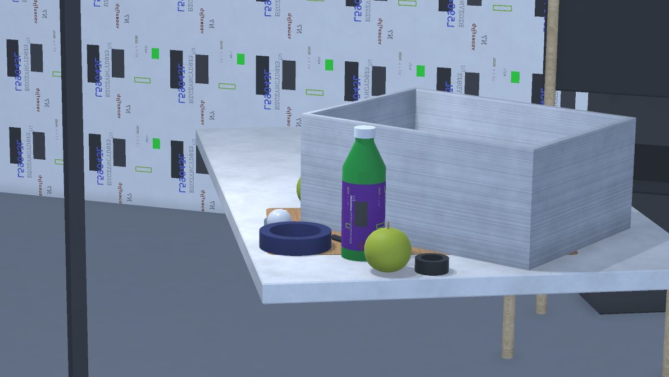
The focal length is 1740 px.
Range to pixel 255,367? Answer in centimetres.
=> 405 centimeters
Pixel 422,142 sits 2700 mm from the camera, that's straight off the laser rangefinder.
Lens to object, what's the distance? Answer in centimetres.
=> 270 centimeters
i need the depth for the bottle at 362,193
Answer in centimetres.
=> 264 centimeters
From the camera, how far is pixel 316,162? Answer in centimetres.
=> 283 centimeters
